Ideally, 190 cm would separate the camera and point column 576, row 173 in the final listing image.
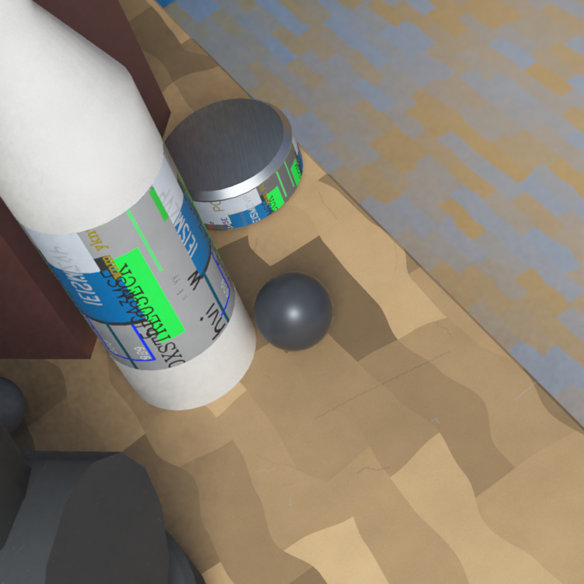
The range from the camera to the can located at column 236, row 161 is 64.7 cm.
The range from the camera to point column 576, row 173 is 182.4 cm.
